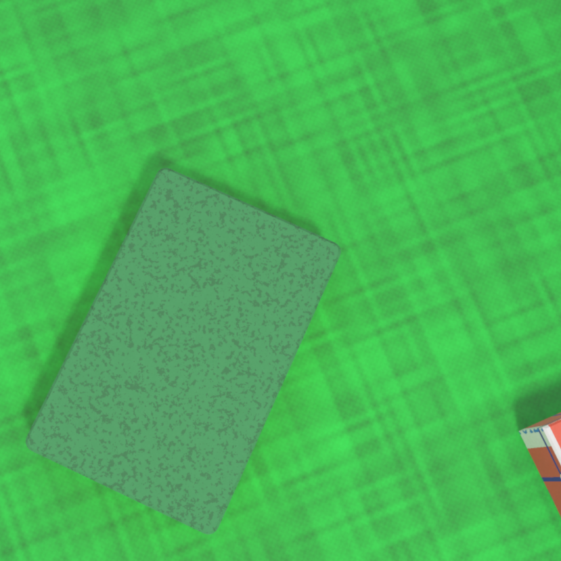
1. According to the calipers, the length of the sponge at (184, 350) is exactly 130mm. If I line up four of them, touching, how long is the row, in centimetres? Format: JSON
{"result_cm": 52}
